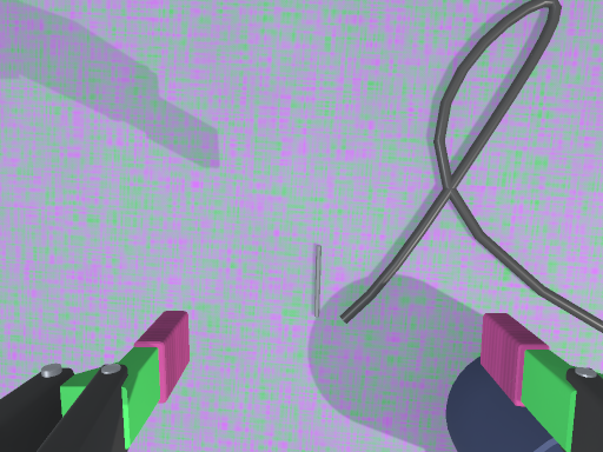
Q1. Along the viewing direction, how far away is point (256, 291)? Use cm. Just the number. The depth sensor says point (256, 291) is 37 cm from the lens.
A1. 37

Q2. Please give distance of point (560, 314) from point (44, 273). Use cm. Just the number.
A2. 41.2

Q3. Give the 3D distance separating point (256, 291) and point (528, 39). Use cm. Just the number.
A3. 28

